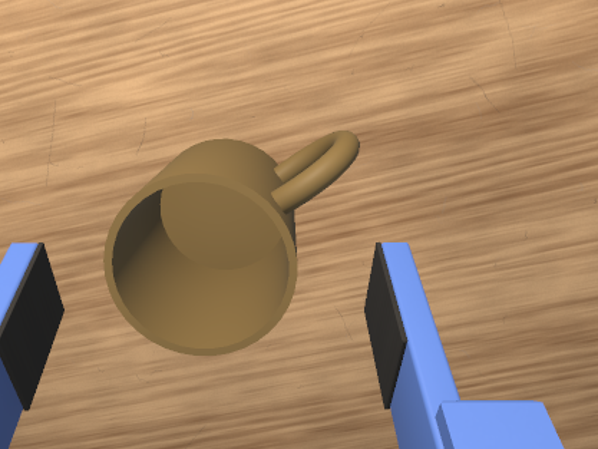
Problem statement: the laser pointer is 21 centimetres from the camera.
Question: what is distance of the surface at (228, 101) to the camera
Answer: 25.4 centimetres

